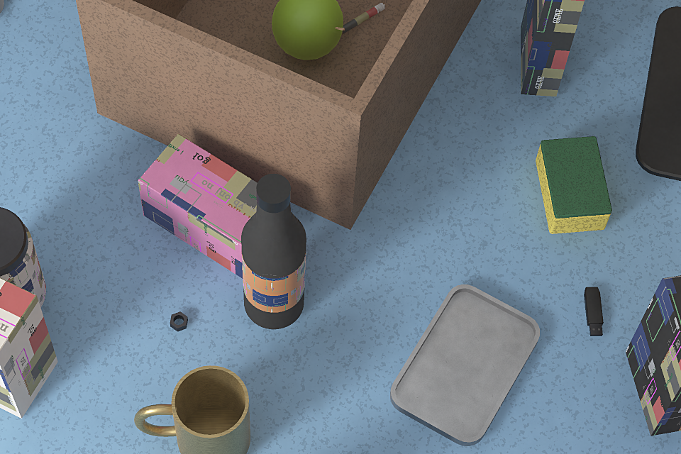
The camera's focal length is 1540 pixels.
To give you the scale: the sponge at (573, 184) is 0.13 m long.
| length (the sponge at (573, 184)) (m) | 0.13 |
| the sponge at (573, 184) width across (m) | 0.09 |
